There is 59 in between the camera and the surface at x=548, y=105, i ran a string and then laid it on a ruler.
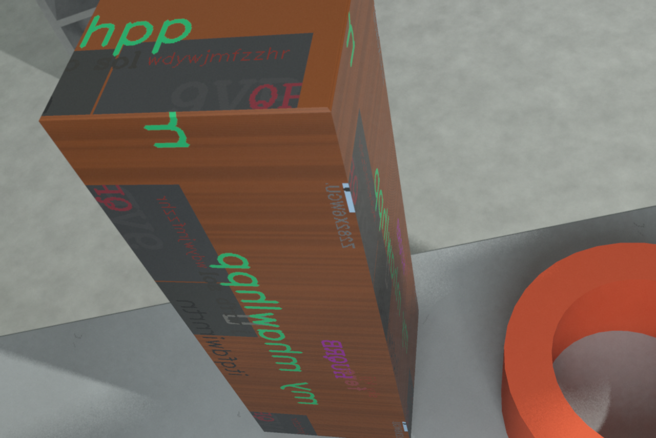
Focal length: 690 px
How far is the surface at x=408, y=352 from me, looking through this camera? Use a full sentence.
The surface at x=408, y=352 sits 12.4 in from the camera.

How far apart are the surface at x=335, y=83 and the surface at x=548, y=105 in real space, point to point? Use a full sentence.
The 3D distance between the surface at x=335, y=83 and the surface at x=548, y=105 comes to 56.8 in.

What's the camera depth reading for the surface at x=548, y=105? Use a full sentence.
The surface at x=548, y=105 is at a depth of 59 in.

